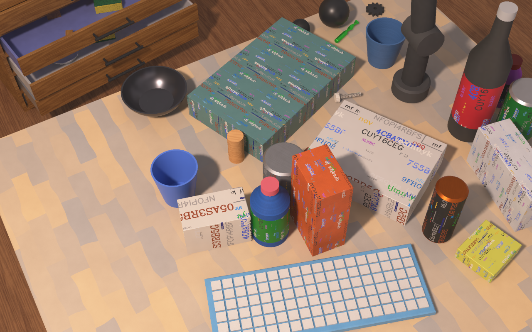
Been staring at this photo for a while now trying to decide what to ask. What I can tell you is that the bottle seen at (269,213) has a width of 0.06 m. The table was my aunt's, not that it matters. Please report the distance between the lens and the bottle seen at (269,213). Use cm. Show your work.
Actual size ≈ 6.0 cm (given)
Edge pixels: (250, 211), (289, 211)
Size in the image = 289 - 250 = 39 px
Focal length ≈ 690 px
Depth = focal length * actual size / size in the image = 690 * 6.0 / 39 = 106.2 cm
